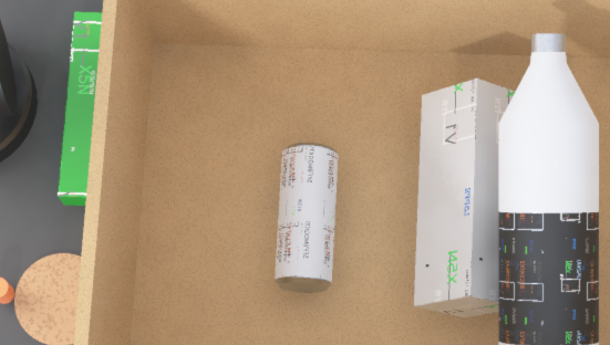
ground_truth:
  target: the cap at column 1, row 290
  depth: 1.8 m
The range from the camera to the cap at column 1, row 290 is 1.8 m.
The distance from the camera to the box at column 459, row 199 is 1.74 m.
